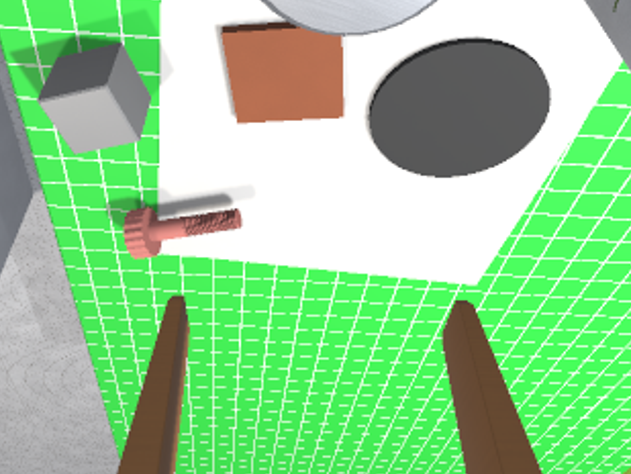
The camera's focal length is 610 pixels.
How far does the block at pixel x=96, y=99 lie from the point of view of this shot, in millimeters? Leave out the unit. 251
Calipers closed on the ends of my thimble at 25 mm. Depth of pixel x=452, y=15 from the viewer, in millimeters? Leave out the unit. 262
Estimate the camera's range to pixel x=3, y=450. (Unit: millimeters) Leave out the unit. 2486
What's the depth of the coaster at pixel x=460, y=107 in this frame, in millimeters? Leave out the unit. 298
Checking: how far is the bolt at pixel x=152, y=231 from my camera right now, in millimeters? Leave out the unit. 346
